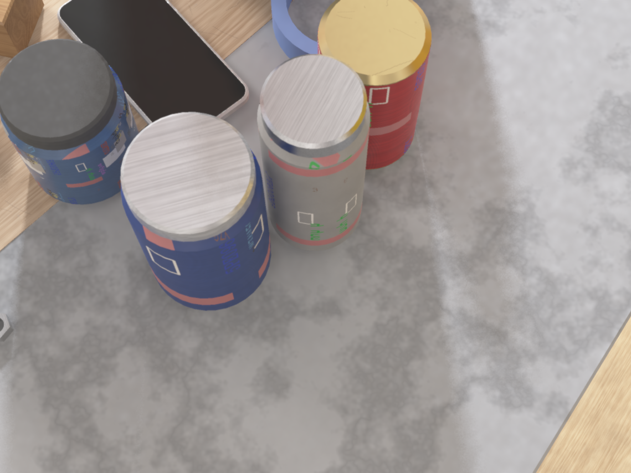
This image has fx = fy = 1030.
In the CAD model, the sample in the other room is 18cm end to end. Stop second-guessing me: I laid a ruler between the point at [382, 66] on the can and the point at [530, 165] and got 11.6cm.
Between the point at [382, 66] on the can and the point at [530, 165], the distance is 11.6cm.
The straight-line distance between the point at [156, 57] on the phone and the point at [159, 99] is 2.4cm.
